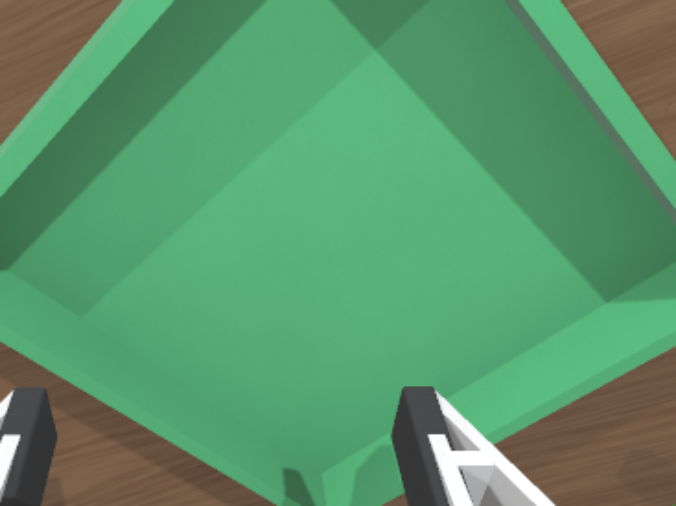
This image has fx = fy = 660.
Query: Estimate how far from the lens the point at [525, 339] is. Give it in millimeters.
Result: 212 millimetres
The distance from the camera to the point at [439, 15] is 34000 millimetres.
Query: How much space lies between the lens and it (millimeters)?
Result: I think there's been a mix-up: it looks like 149 millimetres, not 34000 millimetres.
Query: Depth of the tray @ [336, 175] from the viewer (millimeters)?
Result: 169 millimetres
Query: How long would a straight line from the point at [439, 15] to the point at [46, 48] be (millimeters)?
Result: 88 millimetres
